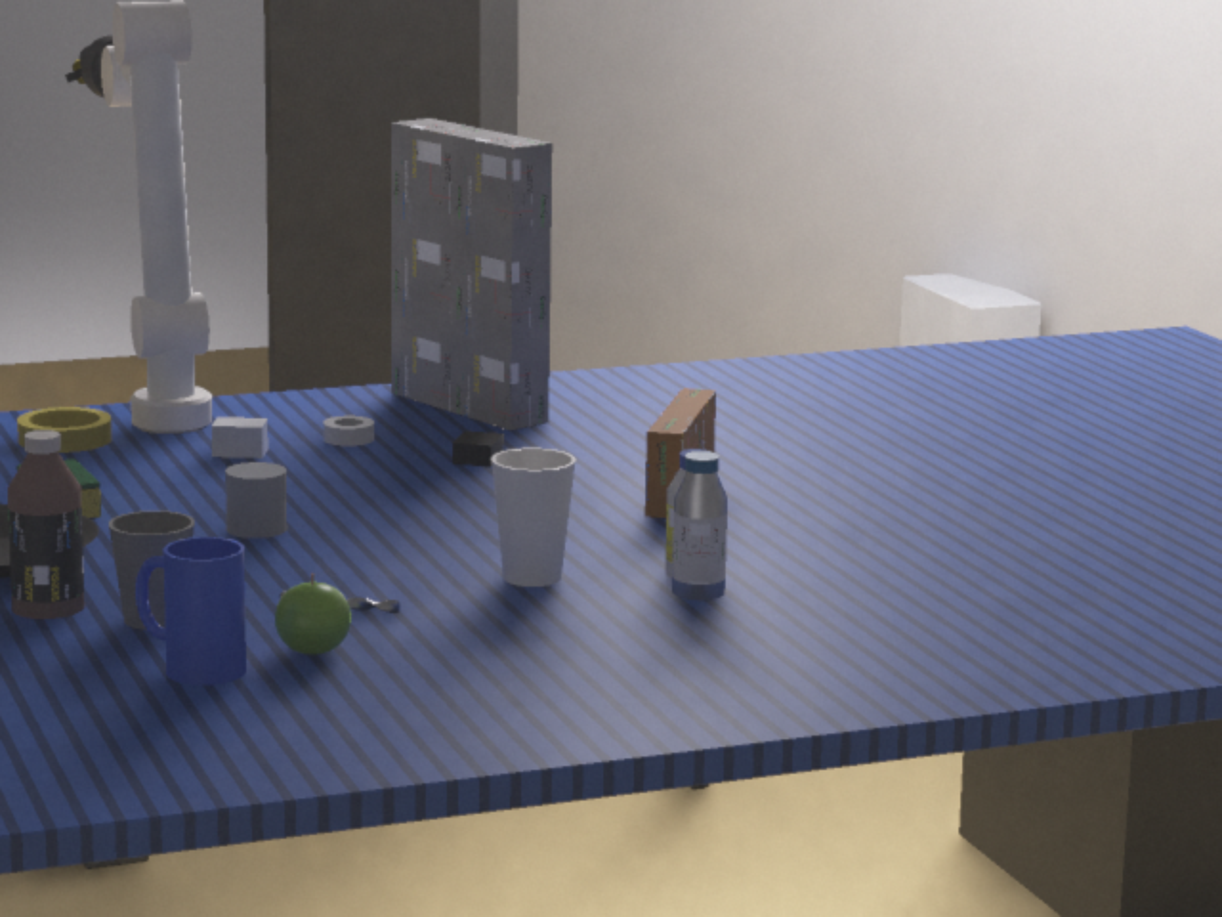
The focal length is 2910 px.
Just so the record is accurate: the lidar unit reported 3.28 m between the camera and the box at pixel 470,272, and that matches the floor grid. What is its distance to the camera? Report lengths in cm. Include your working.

Depth = 328.0 cm (from the question)
So the depth is 328.0 cm.
